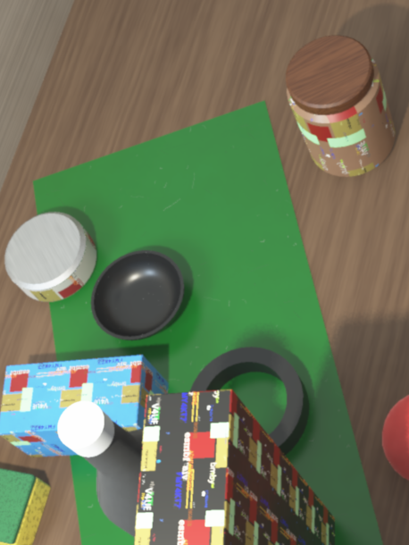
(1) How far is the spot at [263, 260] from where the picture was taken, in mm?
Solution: 1041
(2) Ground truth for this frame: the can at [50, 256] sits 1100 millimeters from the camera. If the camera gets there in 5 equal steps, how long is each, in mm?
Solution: 220
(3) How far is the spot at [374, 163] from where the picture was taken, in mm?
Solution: 1063
